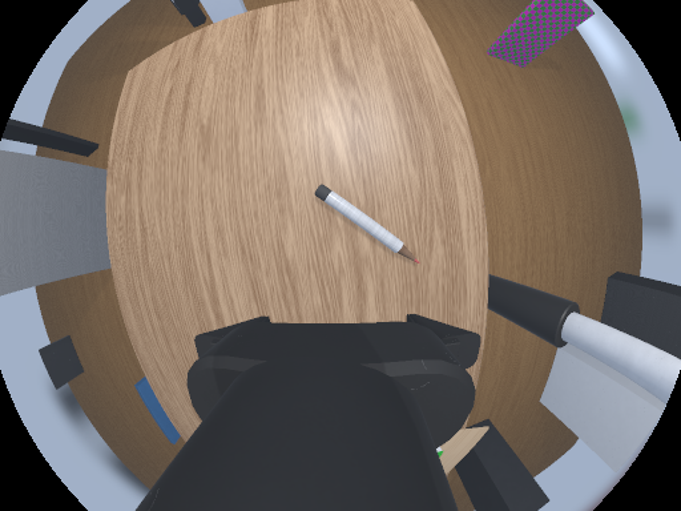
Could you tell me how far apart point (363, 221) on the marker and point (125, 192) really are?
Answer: roughly 35.7 cm
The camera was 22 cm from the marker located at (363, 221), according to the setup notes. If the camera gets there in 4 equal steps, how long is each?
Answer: 5.5 cm
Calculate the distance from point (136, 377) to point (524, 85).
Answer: roughly 353.6 cm
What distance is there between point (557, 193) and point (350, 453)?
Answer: roughly 173.5 cm
